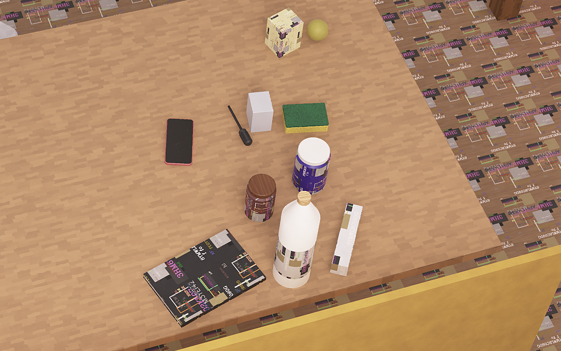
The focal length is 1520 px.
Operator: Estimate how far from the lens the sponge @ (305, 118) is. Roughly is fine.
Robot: Approximately 13 feet.
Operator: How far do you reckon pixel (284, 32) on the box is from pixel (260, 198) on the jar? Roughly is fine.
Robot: Approximately 2 feet.
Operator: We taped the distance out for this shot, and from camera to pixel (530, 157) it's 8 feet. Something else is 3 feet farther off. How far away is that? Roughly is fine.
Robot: 11 feet.
